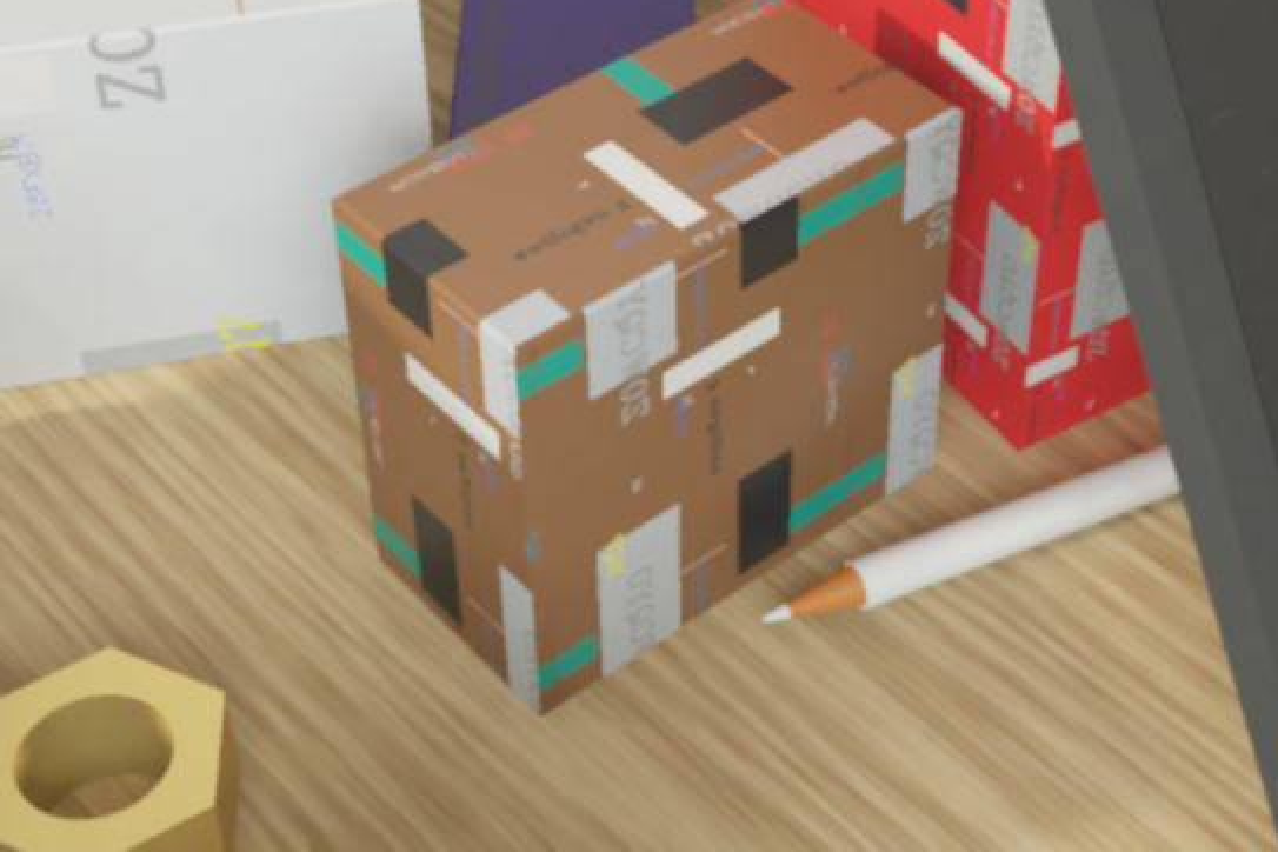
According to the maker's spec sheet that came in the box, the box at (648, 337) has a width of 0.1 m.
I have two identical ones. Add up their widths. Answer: 0.2 m
